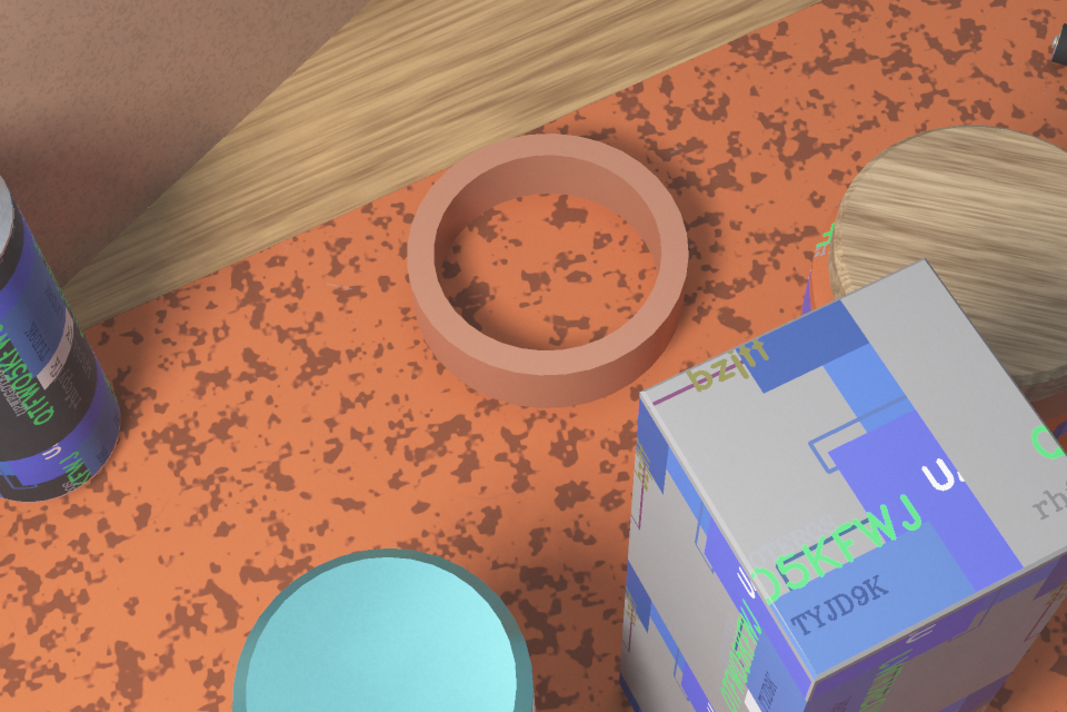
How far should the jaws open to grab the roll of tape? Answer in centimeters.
9.2 cm.

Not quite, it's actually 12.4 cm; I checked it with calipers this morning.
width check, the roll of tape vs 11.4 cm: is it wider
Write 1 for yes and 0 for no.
1

